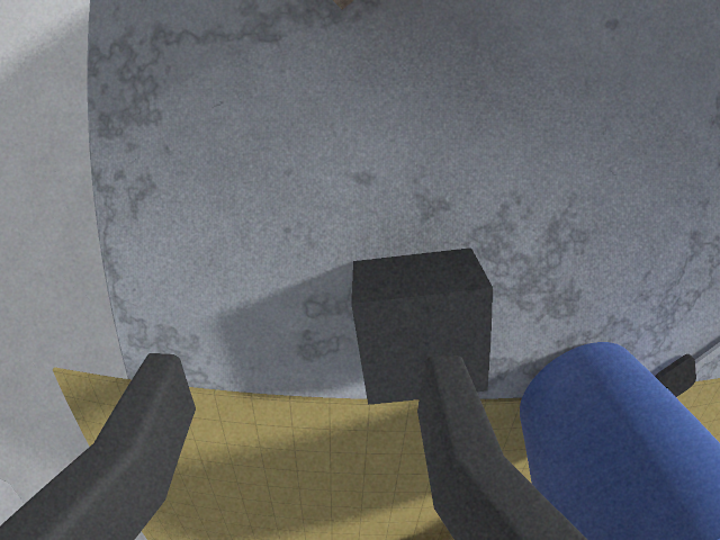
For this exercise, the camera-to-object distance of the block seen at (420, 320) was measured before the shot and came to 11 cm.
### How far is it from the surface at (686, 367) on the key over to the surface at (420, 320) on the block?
13.8 cm.

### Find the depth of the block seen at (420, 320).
11 cm.

